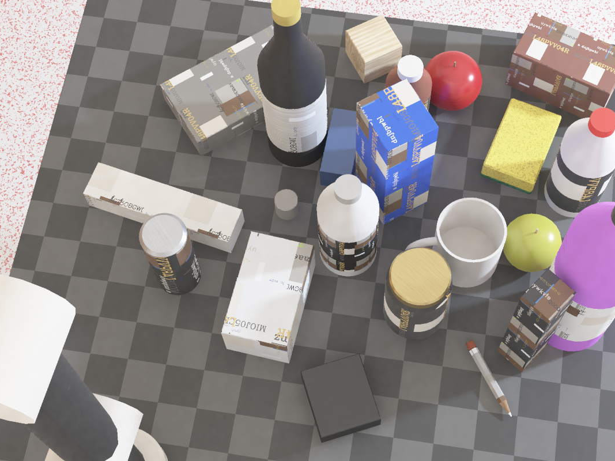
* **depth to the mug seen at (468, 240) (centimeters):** 134.3
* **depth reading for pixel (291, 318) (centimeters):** 124.8
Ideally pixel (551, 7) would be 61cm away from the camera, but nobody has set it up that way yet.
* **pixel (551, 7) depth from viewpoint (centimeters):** 235.1
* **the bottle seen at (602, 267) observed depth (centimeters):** 106.6
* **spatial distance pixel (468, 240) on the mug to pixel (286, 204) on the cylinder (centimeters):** 22.6
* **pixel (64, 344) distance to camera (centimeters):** 131.4
